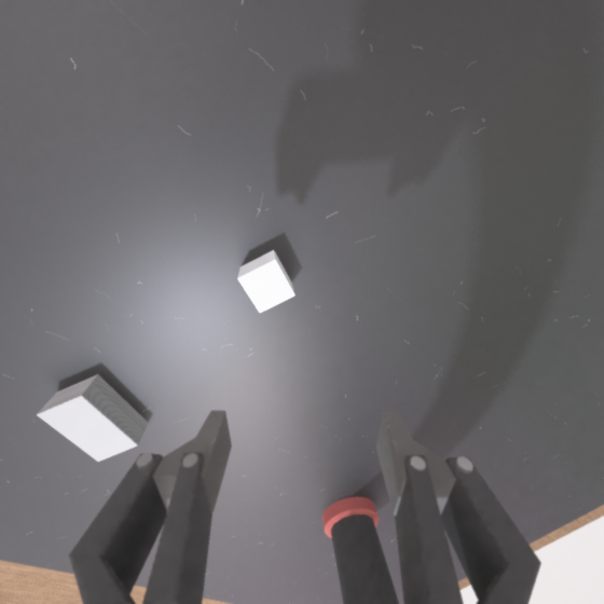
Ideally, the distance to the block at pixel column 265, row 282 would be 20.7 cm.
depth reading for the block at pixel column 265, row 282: 22.3 cm
